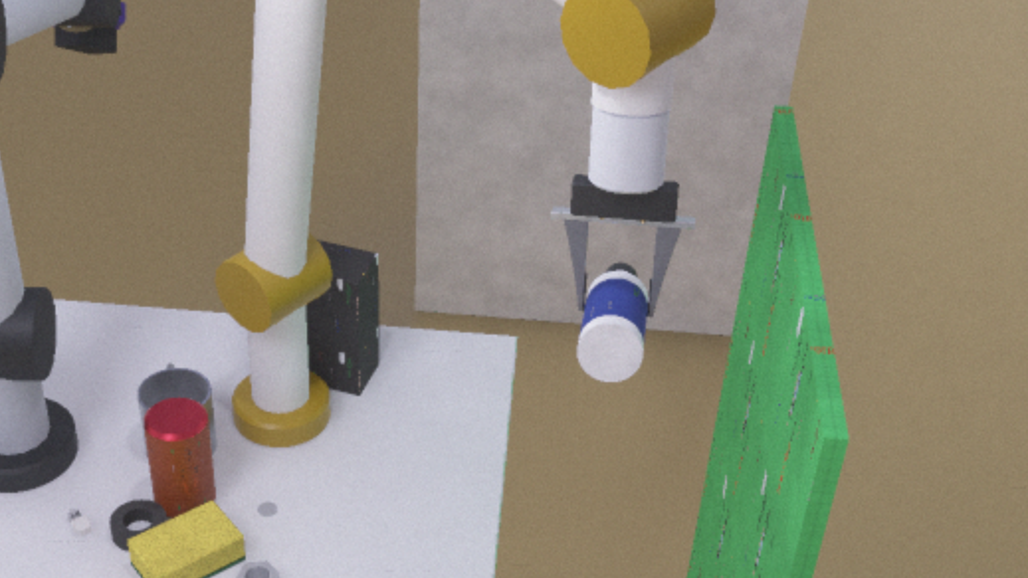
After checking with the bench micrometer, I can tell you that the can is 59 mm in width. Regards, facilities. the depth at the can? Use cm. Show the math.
Actual size = 5.9 cm (as stated)
Endpoints: (150, 460), (211, 453)
Size in the image = √((211 - 150)² + (460 - 453)²) = 61 px
Focal length ≈ 1480 px
Depth = focal length · actual size / size in the image = 1480 · 5.9 / 61 = 143.1 cm
